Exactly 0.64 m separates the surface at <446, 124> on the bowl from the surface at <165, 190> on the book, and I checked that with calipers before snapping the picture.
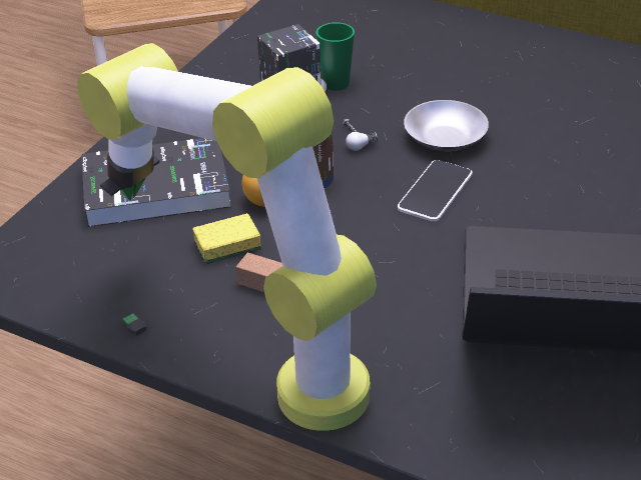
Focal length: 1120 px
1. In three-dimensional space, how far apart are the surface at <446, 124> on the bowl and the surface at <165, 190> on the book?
0.64 m.
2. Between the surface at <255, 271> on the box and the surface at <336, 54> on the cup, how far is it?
0.68 m.
